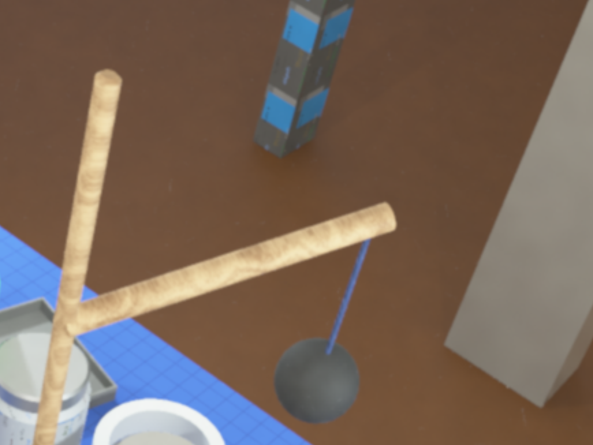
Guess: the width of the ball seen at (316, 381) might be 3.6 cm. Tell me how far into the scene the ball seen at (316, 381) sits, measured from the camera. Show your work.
True size ≈ 4.3 cm
Edge pixels: (275, 380), (358, 380)
Apparent size = 358 - 275 = 83 px
Focal length ≈ 1390 px
Depth = focal length · true size / apparent size = 1390 · 4.3 / 83 = 72.0 cm
